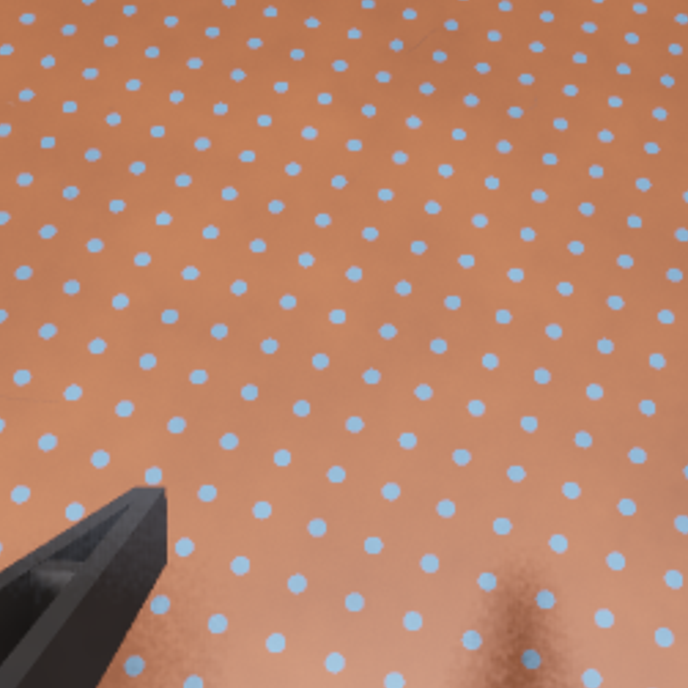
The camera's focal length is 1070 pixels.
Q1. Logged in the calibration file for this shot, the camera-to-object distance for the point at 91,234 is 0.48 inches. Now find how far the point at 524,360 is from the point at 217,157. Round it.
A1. 5 inches

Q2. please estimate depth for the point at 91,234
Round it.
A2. About 15 inches, going by the photo. Is 0.48 inches a typo?

